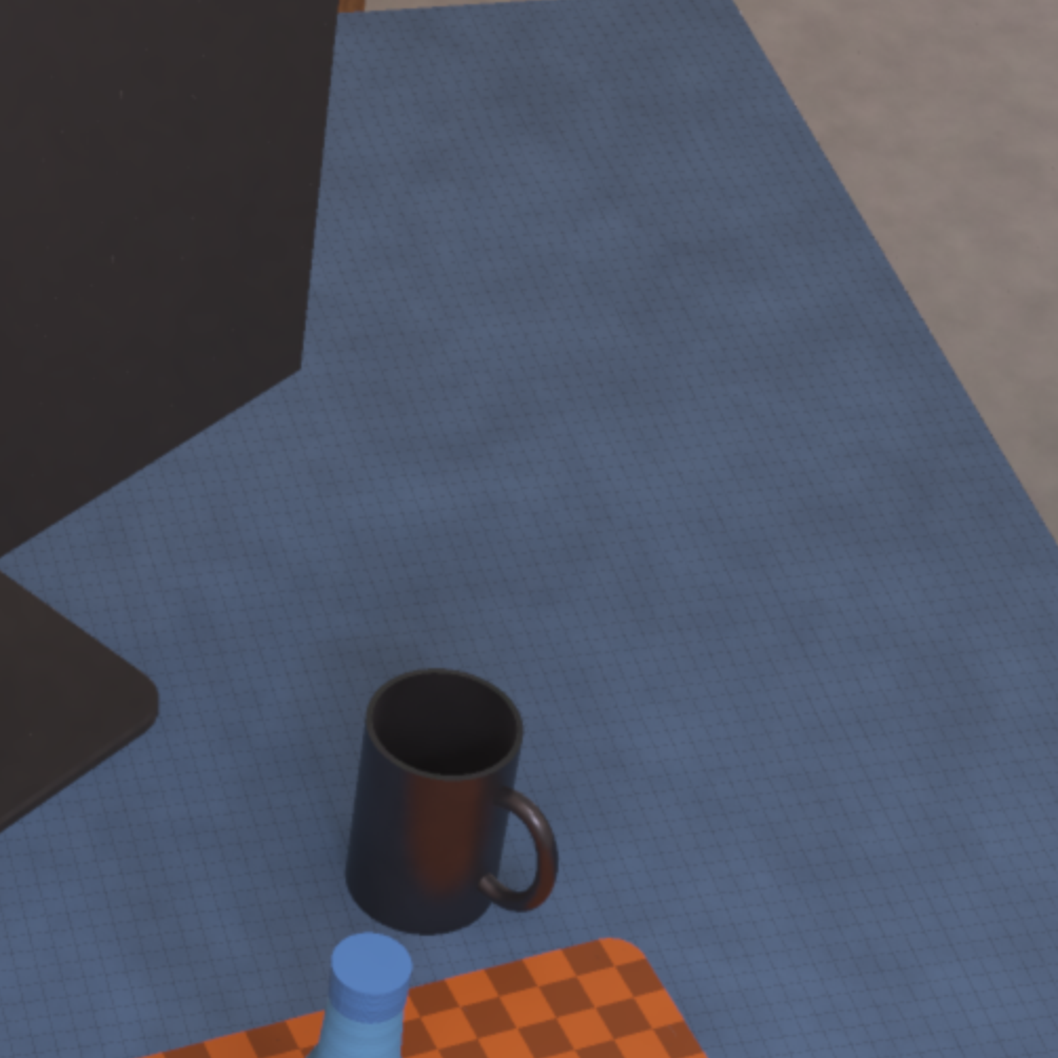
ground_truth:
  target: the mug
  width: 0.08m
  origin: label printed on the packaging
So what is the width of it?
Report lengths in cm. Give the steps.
Real size = 8.0 cm (as stated)
There's nothing to calculate: the width is 8.0 cm.
